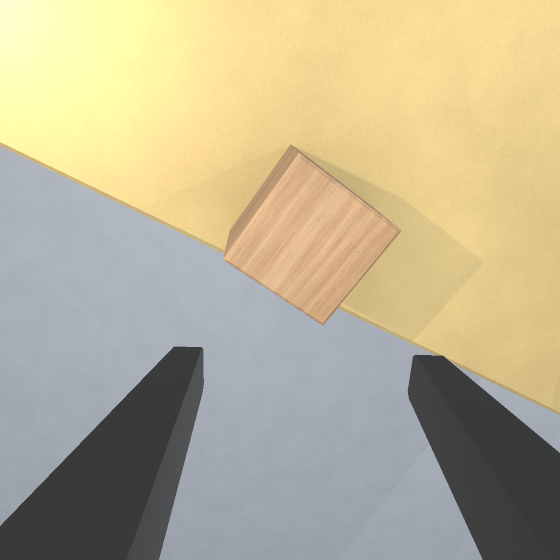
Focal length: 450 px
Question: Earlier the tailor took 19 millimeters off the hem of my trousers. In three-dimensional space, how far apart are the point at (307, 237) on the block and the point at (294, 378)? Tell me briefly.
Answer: Estimated: 854 millimeters.

